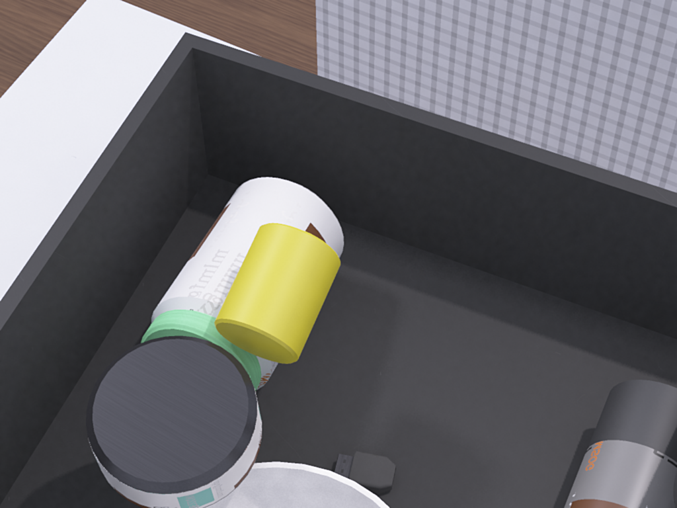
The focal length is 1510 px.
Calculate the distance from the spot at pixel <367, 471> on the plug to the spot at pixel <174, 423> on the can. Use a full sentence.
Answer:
Measured point to point, the spot at pixel <367, 471> on the plug and the spot at pixel <174, 423> on the can are 13.8 cm apart.
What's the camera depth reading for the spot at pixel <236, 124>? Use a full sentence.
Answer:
The camera sees the spot at pixel <236, 124> at a depth of 91 cm.
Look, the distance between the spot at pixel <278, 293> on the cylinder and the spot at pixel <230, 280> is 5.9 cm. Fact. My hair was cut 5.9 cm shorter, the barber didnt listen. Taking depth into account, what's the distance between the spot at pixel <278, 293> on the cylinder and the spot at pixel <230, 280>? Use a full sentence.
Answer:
The spot at pixel <278, 293> on the cylinder and the spot at pixel <230, 280> are 5.9 cm apart.
